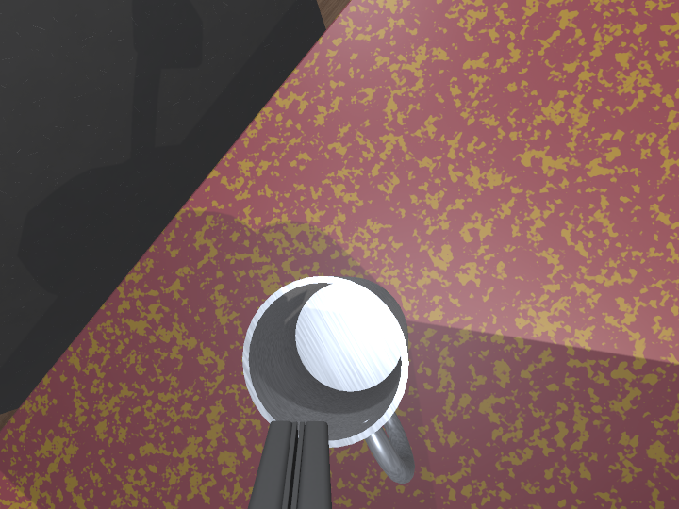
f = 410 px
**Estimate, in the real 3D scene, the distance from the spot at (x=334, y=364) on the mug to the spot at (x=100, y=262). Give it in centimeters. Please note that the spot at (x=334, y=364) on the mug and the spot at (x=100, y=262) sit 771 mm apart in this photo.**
Straight-line distance, the spot at (x=334, y=364) on the mug to the spot at (x=100, y=262): 77.1 centimetres.

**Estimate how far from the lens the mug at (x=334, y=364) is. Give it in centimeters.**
In camera coordinates, the mug at (x=334, y=364) has a depth of 26.3 centimetres.

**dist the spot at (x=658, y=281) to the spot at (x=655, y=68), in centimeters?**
The straight-line distance between the spot at (x=658, y=281) and the spot at (x=655, y=68) is 12.7 centimetres.

